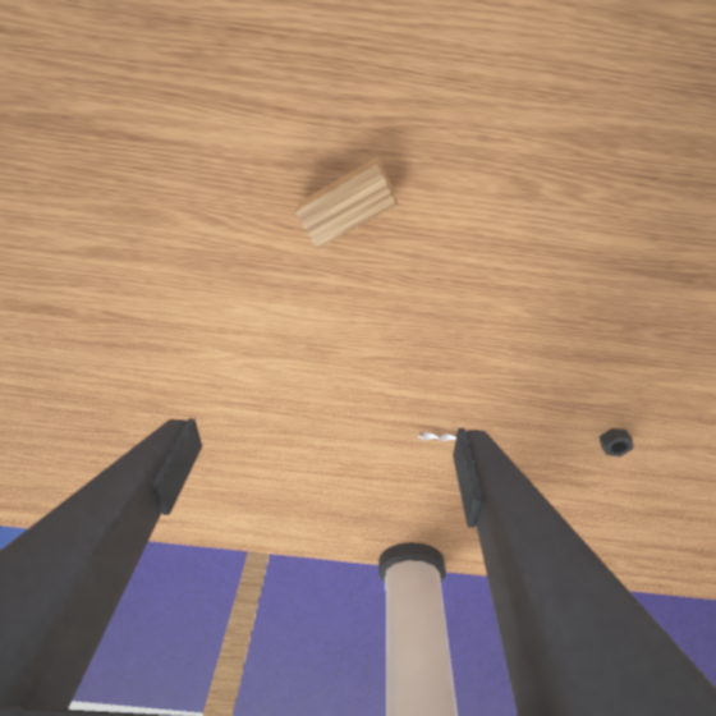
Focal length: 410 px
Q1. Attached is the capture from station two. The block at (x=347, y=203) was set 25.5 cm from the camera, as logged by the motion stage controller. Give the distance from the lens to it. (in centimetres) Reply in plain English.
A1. The camera is 25.5 cm from the block at (x=347, y=203).

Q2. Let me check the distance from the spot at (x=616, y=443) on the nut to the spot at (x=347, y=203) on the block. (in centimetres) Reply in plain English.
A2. It comes to 33.8 cm.

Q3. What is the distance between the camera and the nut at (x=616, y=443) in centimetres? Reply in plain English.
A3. 39.2 cm.

